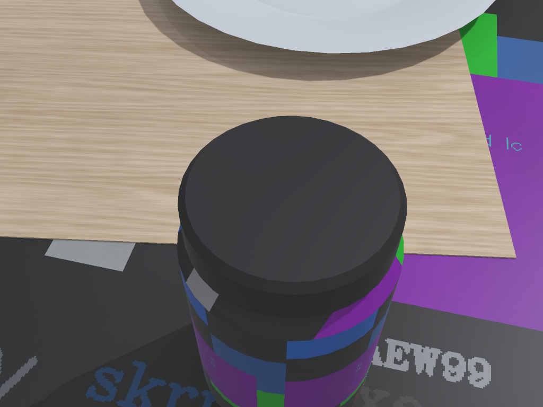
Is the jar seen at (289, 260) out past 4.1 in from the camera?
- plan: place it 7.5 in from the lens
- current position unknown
yes
